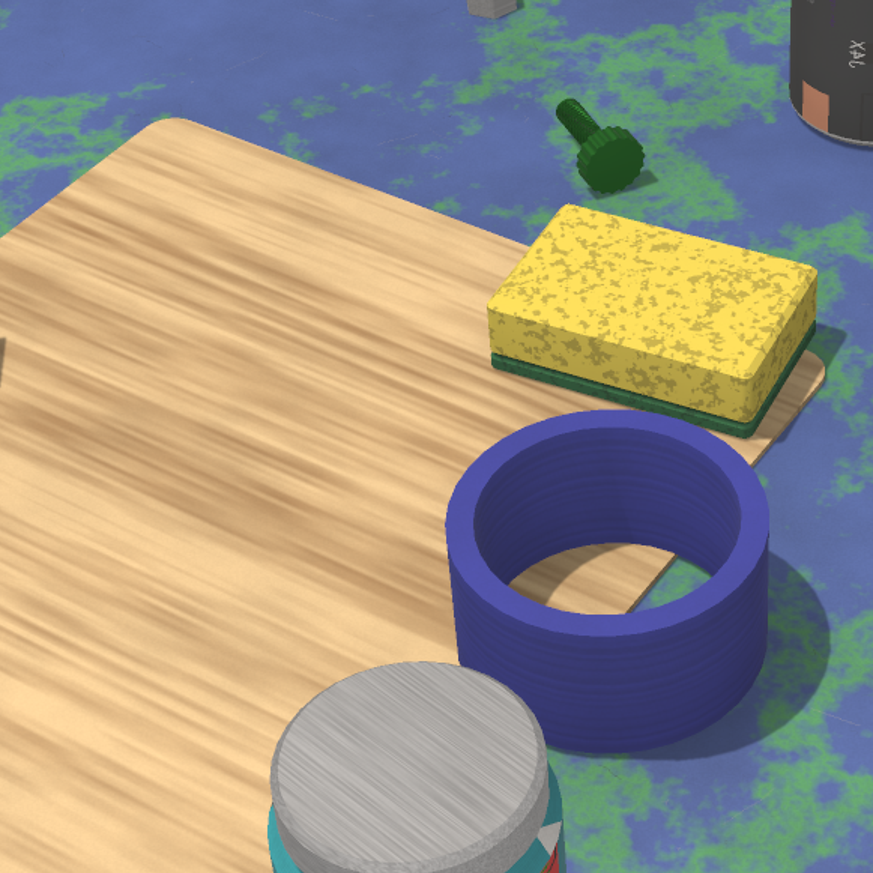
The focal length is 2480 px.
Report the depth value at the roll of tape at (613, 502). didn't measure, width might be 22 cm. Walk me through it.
Real size: about 8.7 cm
Edges: (451, 581), (767, 581)
Size in pixels = 767 - 451 = 316 px
Distance from the camera = focal length * real size / size in pixels = 2480 * 8.7 / 316 = 68.3 cm
